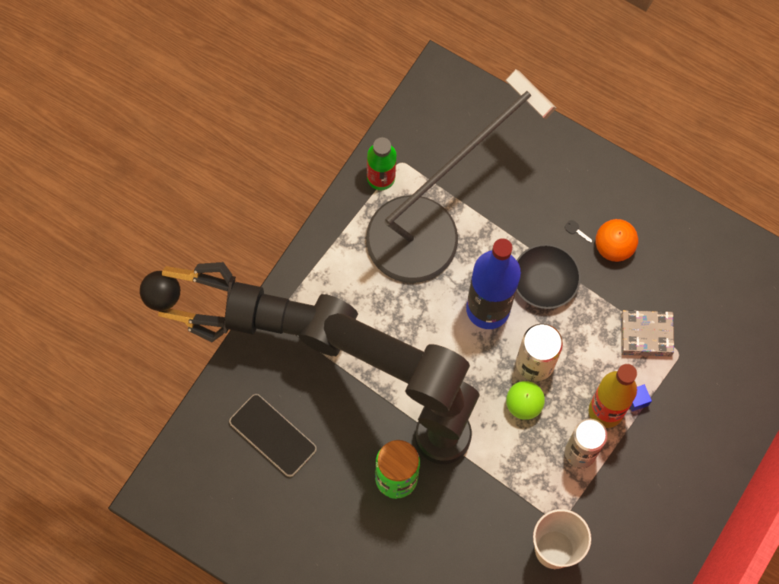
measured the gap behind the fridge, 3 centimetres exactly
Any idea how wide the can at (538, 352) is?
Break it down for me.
Distance from the camera: about 266.6 cm
Opposite edges: (520, 346), (558, 358)
Size in pixels = sqrt((558 - 520)^2 + (358 - 346)^2) = 40 px
Focal length: about 1650 px
True size = distance from the camera * size in pixels / focal length = 266.6 * 40 / 1650 = 6.5 cm
